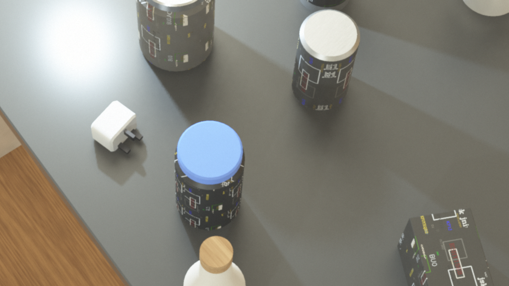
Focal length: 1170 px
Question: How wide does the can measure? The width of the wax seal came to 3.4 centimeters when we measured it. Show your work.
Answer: Depth ~ 128.9 cm
Edges: (296, 52), (353, 67)
Size in pixels = sqrt((353 - 296)**2 + (67 - 52)**2) = 59 px
True size = depth * size in pixels / focal length = 128.9 * 59 / 1170 = 6.5 cm
